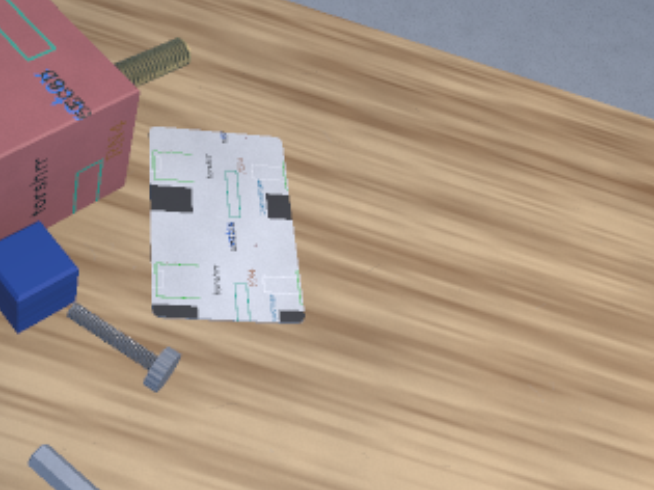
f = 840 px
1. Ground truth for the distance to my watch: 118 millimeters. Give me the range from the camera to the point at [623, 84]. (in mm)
1987
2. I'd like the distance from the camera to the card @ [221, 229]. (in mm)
307
